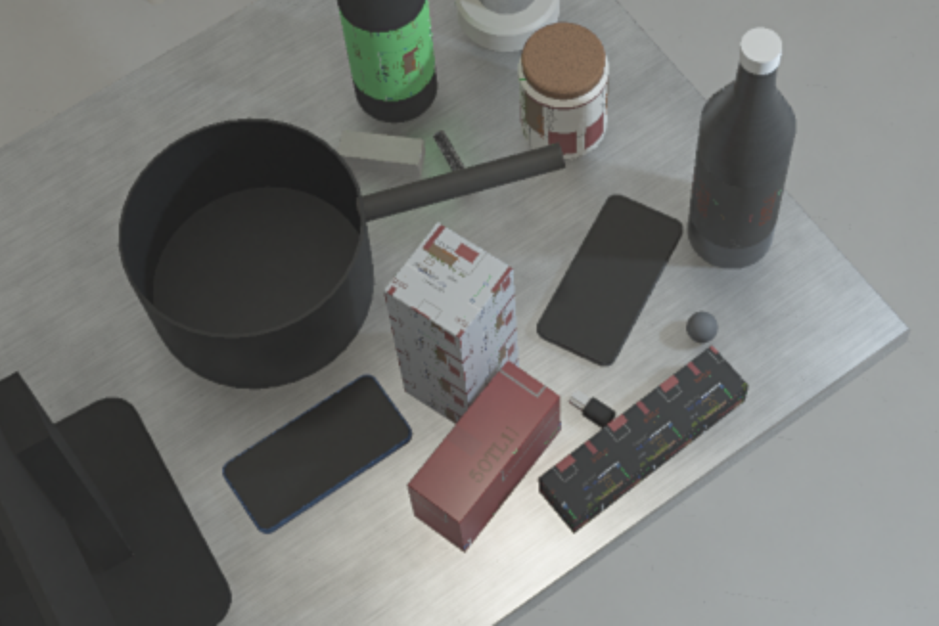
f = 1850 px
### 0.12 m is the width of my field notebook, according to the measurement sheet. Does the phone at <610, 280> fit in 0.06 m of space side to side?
no

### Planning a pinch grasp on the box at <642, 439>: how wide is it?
For the box at <642, 439>, the width is 0.05 m.

